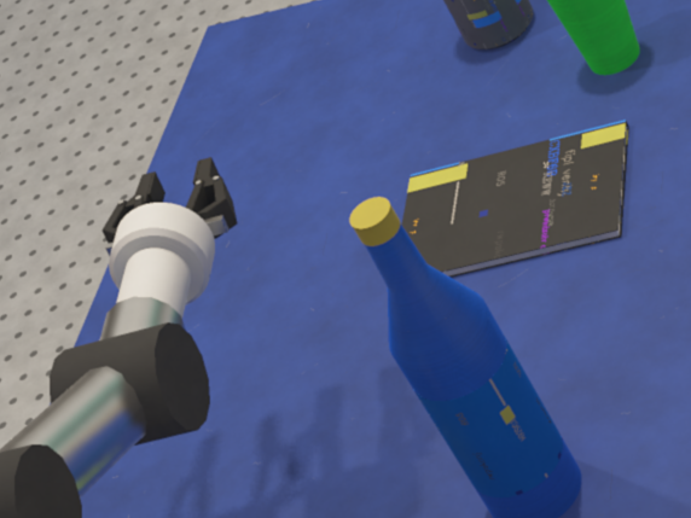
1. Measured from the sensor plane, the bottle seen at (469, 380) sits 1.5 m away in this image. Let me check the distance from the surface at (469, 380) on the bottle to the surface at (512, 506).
0.14 m
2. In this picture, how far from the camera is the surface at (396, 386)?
1.79 m
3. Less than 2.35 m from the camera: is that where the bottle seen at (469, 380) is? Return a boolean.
true
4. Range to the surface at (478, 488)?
1.59 m
